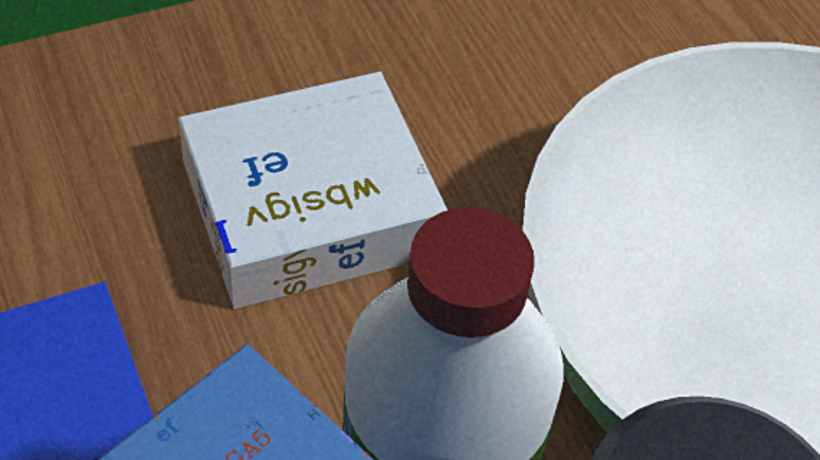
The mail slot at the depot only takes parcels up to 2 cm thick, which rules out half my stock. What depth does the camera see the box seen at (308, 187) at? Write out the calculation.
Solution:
Real size ≈ 8.6 cm
Opposite edges: (201, 214), (420, 157)
Size in the image = √((420 - 201)² + (214 - 157)²) = 226 px
Focal length ≈ 1330 px
Depth = focal length × real size / size in the image = 1330 × 8.6 / 226 = 50.6 cm
